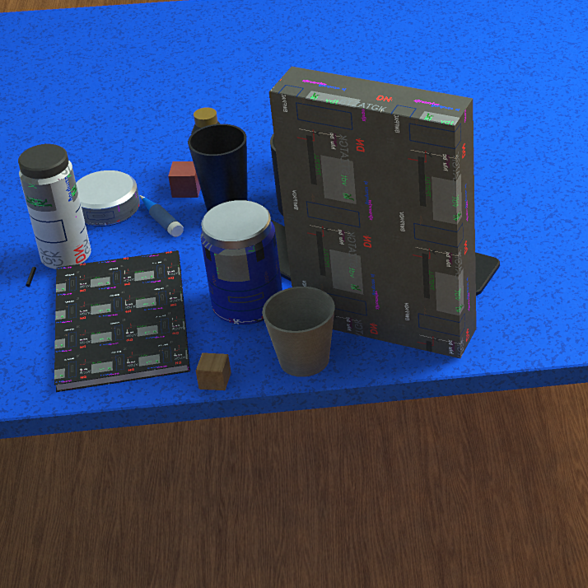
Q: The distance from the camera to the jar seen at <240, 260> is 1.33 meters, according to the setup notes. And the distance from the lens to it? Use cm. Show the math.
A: Distance = 133.0 cm (your figure)
There's nothing to calculate: the depth is 133.0 cm.
